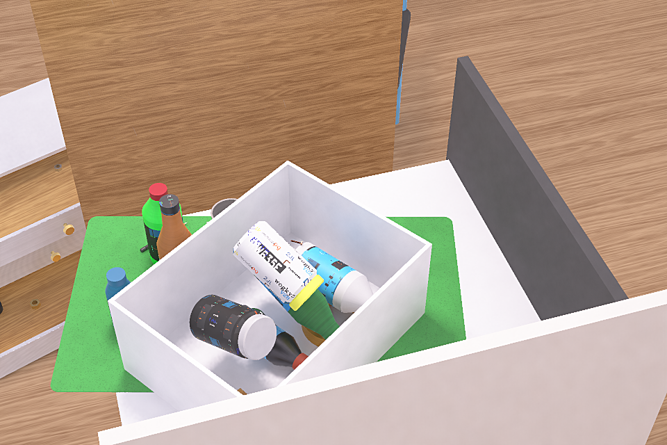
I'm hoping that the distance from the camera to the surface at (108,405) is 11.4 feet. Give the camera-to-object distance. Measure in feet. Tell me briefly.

8.7 feet or so.

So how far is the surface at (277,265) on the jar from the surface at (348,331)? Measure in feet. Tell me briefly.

Looks like 0.5 feet.

